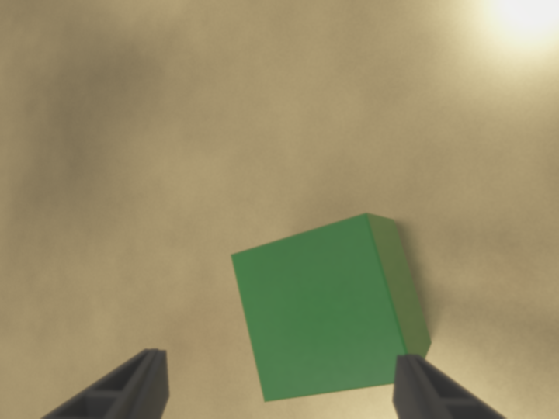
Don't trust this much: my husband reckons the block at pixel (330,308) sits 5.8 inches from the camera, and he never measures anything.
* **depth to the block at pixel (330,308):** 4.5 inches
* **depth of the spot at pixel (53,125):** 9.2 inches
